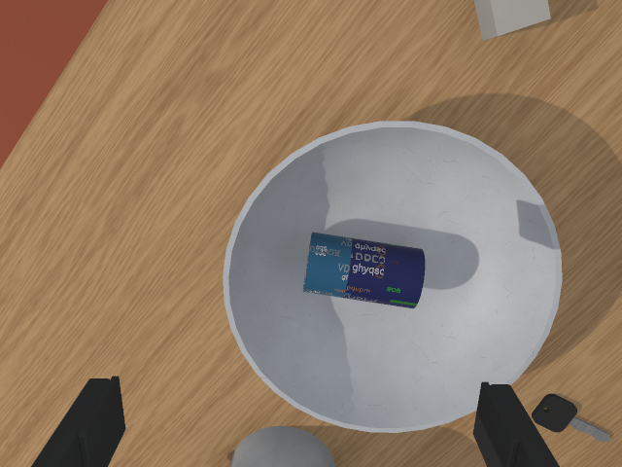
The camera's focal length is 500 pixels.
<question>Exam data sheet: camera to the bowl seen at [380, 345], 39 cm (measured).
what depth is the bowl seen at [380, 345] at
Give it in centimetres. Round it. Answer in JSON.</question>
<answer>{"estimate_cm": 39}</answer>
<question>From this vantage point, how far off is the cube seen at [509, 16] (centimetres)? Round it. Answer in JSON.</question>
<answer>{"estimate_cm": 30}</answer>
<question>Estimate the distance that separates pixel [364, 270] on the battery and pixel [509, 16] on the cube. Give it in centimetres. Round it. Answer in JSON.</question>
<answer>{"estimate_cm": 18}</answer>
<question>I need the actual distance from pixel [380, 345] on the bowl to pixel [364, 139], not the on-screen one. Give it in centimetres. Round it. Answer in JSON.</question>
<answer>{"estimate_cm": 17}</answer>
